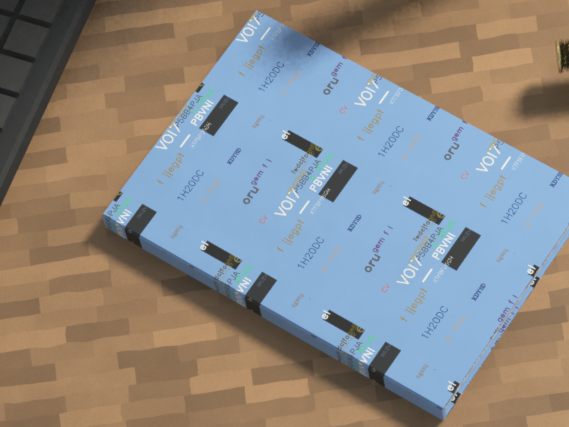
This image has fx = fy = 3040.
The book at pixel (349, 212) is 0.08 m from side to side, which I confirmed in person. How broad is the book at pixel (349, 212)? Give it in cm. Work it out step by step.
Physical size = 8.0 cm (as stated)
Answer: 8.0 cm
